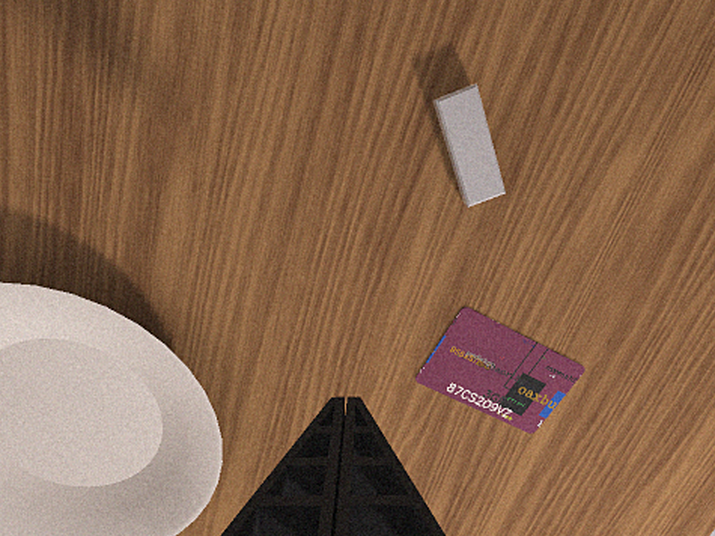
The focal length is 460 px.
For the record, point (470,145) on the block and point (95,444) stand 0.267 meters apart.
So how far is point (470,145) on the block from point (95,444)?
0.267 meters
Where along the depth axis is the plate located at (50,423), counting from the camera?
0.266 meters
